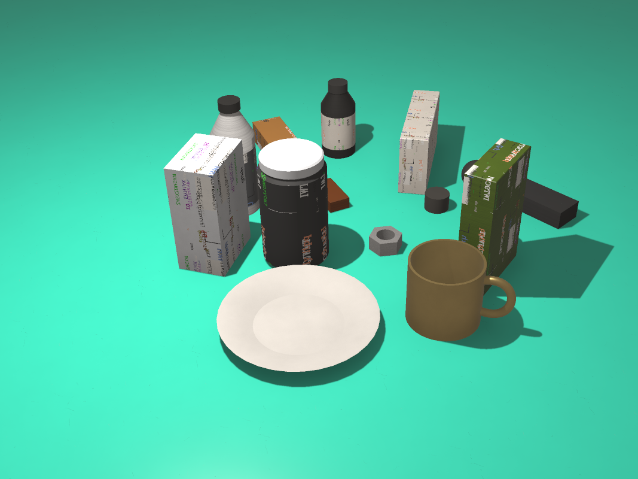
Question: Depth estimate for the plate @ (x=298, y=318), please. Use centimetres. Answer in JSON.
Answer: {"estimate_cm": 97.4}

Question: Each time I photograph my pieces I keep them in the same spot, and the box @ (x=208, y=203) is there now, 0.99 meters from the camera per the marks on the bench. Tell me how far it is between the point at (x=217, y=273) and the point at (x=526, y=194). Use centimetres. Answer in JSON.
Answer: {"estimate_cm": 44}

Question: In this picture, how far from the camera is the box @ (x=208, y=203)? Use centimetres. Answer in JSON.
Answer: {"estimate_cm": 99}

